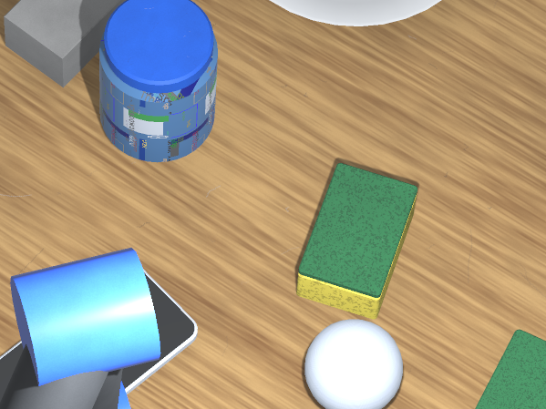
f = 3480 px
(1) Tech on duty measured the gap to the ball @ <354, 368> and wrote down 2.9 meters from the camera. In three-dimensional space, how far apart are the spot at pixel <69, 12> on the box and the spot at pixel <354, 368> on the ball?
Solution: 0.44 meters
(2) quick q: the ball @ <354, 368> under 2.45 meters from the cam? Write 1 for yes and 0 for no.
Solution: 0
